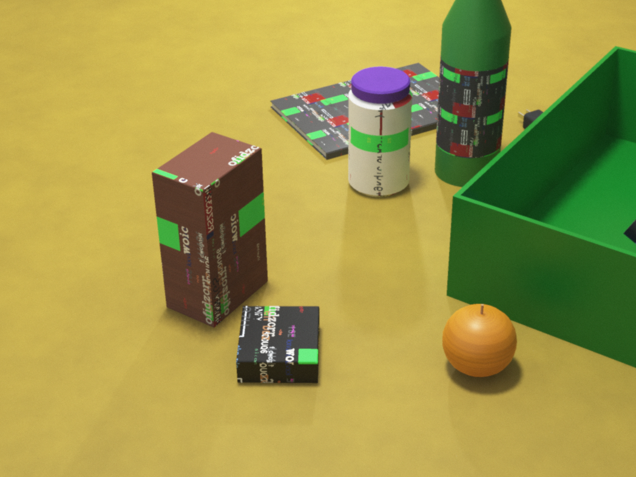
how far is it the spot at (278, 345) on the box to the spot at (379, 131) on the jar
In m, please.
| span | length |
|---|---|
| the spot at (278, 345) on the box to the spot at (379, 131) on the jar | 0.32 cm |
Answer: It looks closer to 0.315 m, so I'd double-check that 0.32 cm.
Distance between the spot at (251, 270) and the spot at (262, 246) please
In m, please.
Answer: Approx. 0.027 m
